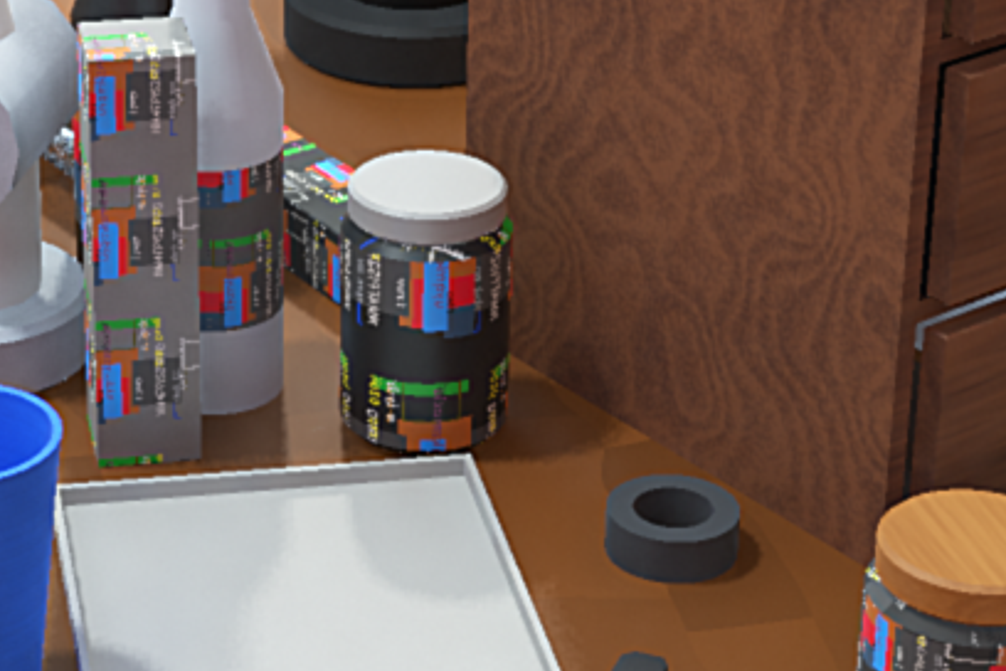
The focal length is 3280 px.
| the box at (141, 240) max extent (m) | 0.19 |
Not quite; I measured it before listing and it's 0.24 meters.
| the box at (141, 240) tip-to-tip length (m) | 0.24 |
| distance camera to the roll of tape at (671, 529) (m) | 1.64 |
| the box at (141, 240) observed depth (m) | 1.69 |
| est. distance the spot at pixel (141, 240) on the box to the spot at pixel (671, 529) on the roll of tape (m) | 0.31 |
